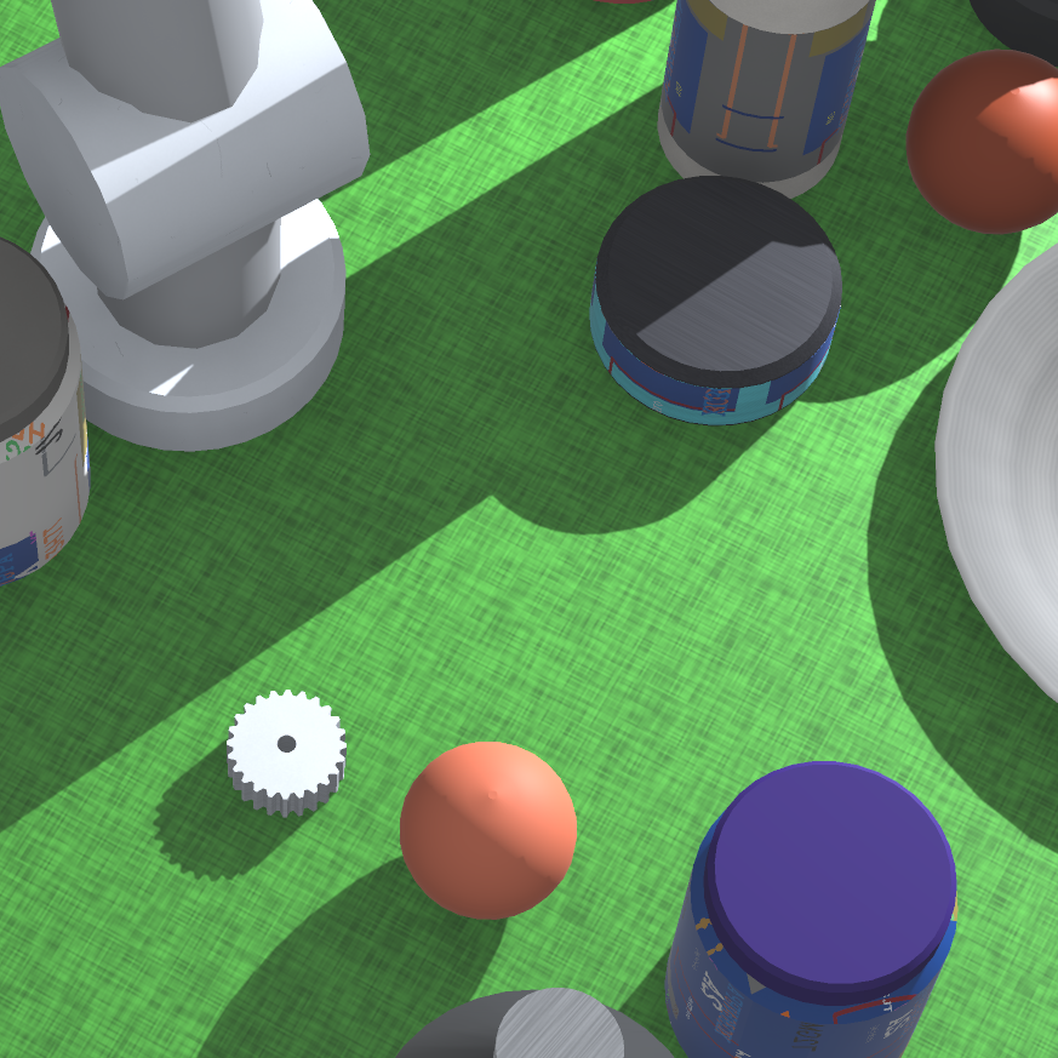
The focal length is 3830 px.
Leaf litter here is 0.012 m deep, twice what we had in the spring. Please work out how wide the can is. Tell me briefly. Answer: About 0.084 m across.
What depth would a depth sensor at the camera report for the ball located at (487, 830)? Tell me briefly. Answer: Maybe 1.196 m.
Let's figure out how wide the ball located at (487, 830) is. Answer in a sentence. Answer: My estimate is 0.056 m.
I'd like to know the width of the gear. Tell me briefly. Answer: Just about 0.039 m.
